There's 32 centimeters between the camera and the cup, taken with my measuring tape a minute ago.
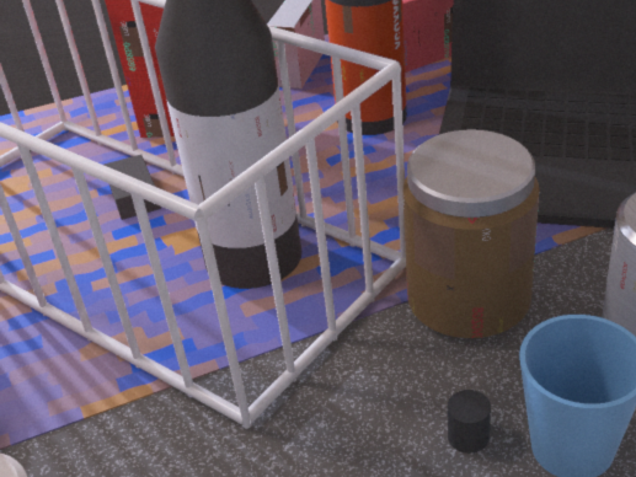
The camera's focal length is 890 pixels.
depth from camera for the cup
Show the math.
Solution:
Depth: about 32.0 cm (your figure)
Answer: 32.0 cm
